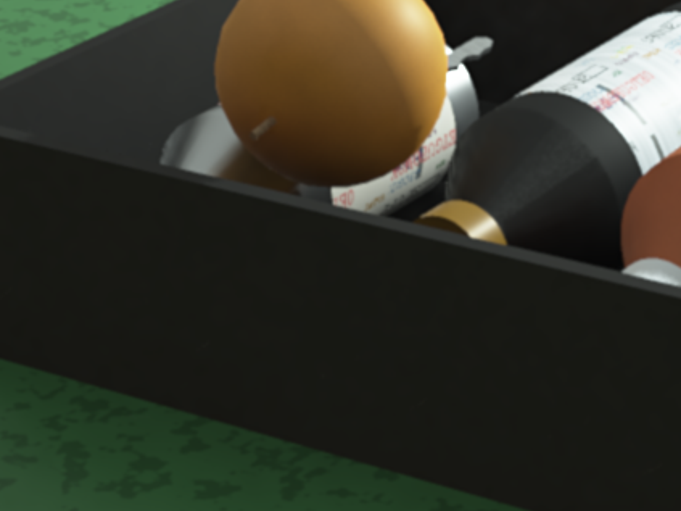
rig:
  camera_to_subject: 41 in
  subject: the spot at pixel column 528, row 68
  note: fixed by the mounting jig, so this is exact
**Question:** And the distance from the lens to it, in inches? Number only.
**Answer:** 41

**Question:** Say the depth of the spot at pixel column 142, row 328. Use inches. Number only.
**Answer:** 33

